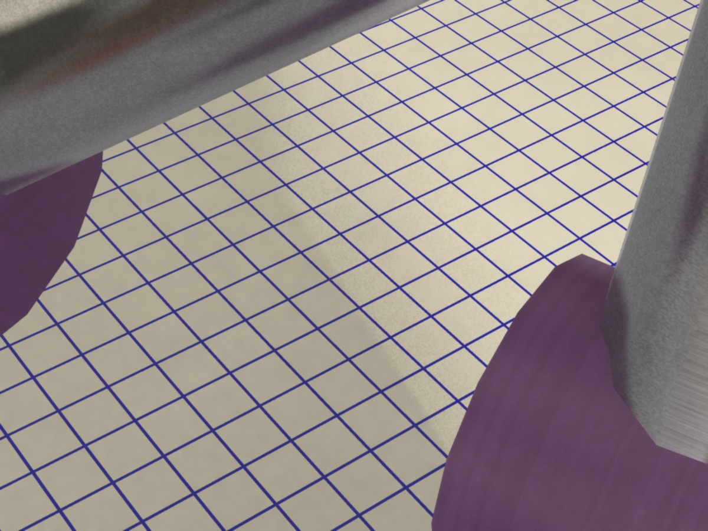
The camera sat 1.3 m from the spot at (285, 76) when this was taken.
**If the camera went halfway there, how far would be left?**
0.65 m.

